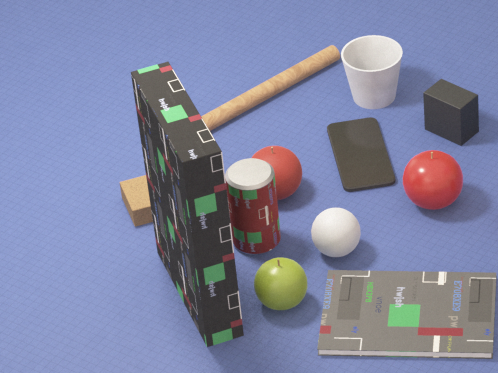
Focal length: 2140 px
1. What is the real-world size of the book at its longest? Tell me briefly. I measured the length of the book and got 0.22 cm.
About 0.22 metres, going by the photo. Is 0.22 cm a typo?
